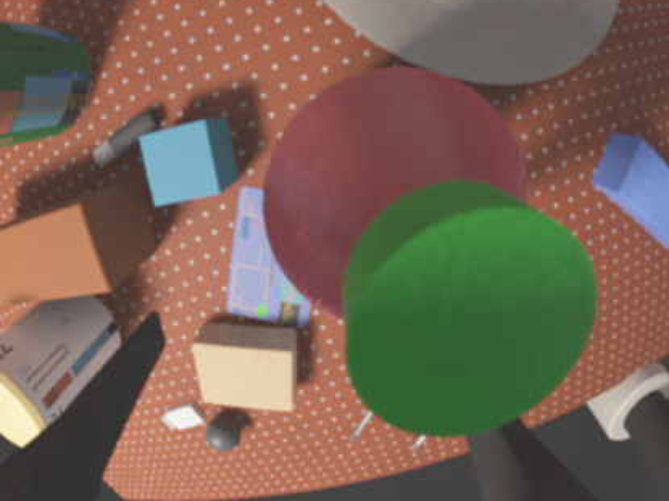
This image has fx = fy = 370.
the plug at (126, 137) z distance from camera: 18.3 centimeters
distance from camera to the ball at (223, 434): 25.1 centimeters
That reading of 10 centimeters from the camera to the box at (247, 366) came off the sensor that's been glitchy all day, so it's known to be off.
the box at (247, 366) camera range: 22.2 centimeters
